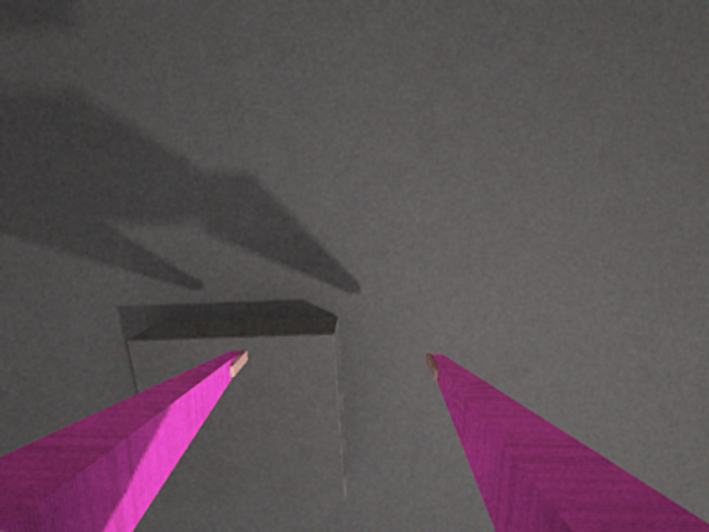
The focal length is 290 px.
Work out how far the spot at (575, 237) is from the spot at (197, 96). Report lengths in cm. 23.4
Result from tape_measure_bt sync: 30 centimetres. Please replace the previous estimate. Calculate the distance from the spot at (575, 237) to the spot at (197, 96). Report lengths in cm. 30
